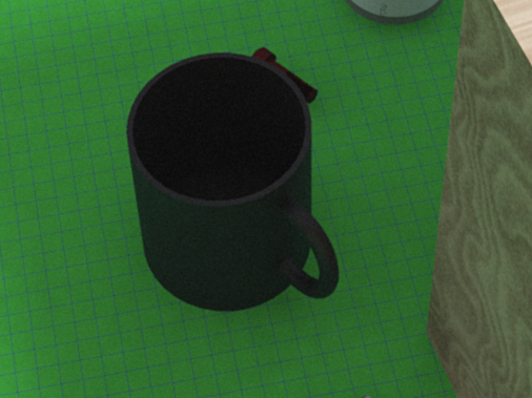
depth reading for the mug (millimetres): 940
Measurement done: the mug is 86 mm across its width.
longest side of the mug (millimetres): 134
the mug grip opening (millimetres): 86
